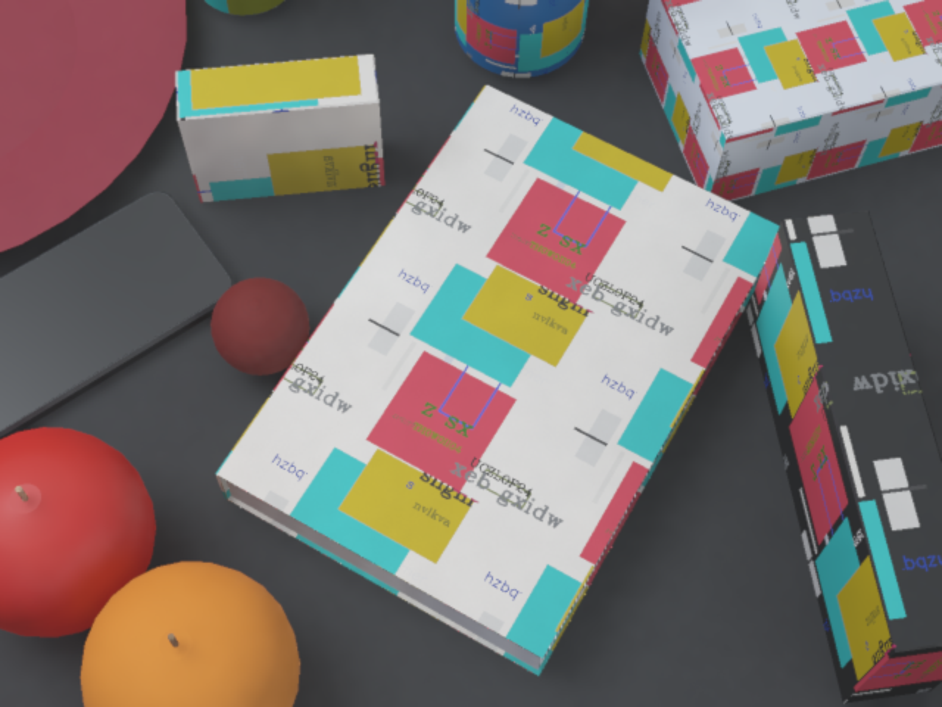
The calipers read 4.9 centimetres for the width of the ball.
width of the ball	4.9 centimetres
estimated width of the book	18.3 centimetres
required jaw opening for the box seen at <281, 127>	10.1 centimetres
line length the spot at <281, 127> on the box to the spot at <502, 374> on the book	17.2 centimetres
